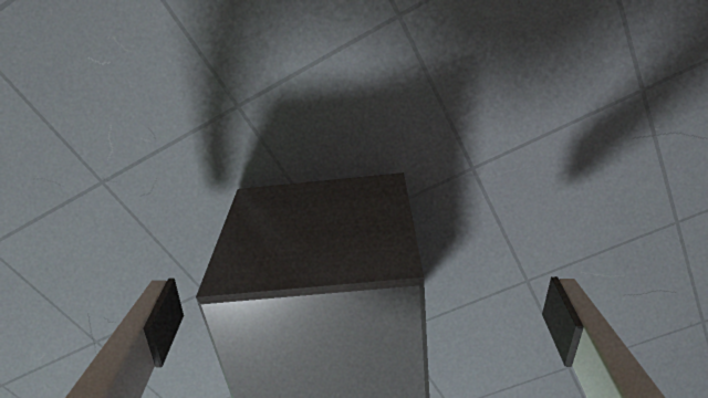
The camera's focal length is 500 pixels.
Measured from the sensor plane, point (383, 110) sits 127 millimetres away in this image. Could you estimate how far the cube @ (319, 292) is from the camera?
It's 99 millimetres away.

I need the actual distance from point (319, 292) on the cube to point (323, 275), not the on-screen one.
It comes to 4 millimetres.

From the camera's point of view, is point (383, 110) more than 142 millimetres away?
No

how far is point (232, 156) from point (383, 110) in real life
42 millimetres

